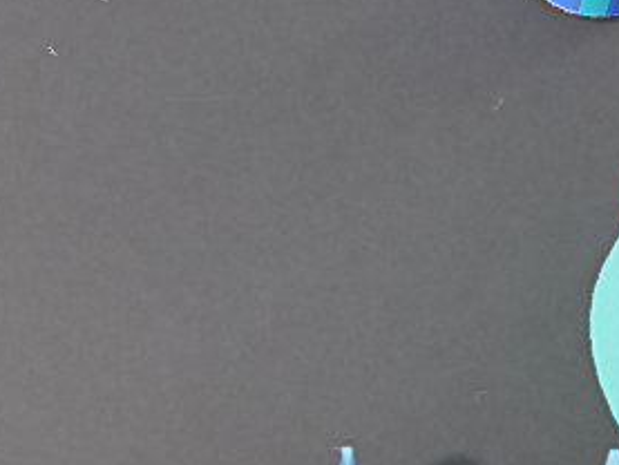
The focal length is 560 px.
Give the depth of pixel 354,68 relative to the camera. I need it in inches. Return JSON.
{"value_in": 8.9}
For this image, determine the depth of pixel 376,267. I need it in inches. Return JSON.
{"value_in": 6.9}
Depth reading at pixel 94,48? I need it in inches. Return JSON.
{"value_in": 10}
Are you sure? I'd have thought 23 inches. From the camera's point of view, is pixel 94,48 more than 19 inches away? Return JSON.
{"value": false}
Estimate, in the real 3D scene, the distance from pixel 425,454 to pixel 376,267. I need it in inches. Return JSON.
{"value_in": 2.3}
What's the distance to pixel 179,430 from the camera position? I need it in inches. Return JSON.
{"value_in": 6.3}
